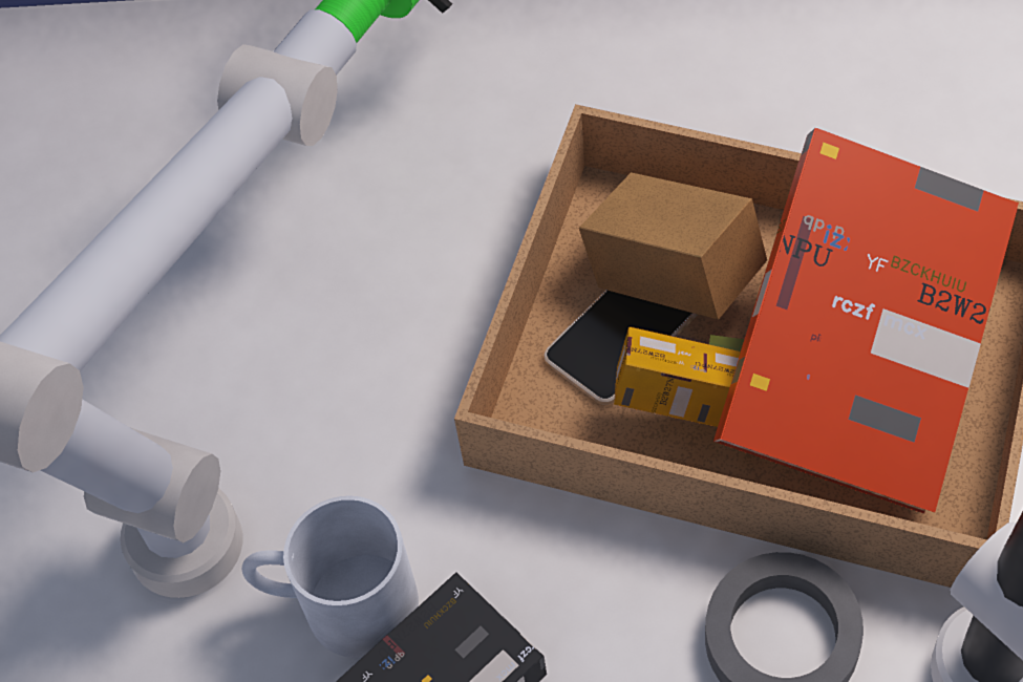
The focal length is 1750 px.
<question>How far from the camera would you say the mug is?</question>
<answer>Approximately 1.28 metres</answer>
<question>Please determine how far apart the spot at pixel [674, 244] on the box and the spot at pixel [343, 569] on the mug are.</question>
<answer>Approximately 0.34 metres</answer>
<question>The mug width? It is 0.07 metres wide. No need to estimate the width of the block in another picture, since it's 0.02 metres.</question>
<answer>0.07 metres</answer>
